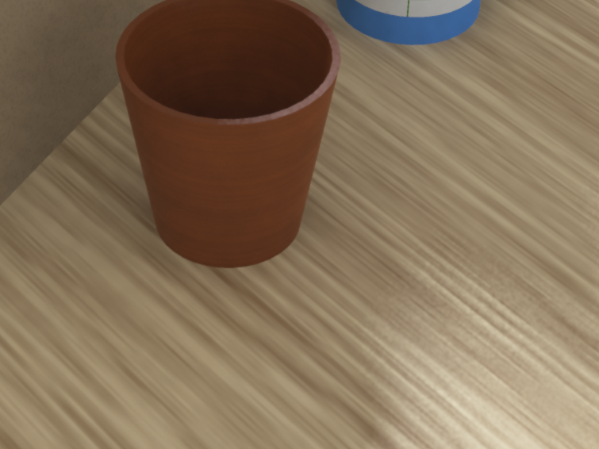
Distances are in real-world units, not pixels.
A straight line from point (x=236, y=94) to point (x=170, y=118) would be 8 centimetres long.
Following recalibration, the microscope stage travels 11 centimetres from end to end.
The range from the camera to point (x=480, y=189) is 71.2 centimetres.
